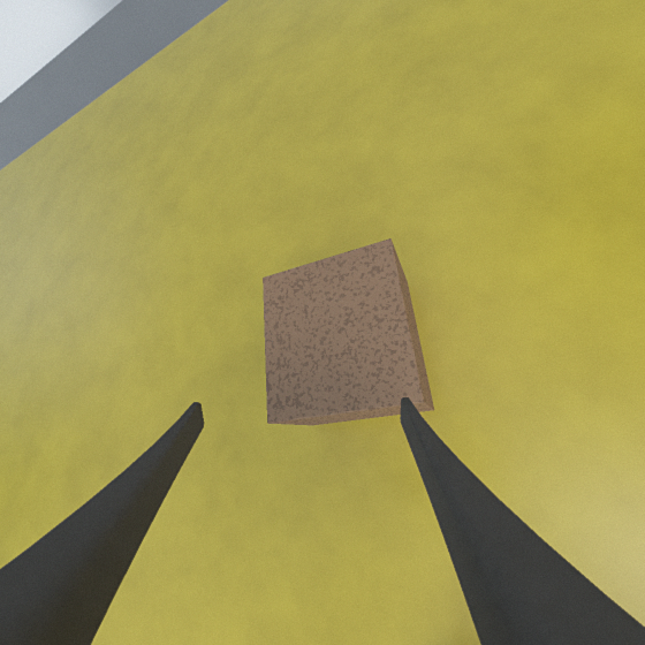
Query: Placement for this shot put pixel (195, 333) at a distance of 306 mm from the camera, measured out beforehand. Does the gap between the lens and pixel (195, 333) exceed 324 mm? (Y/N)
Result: N
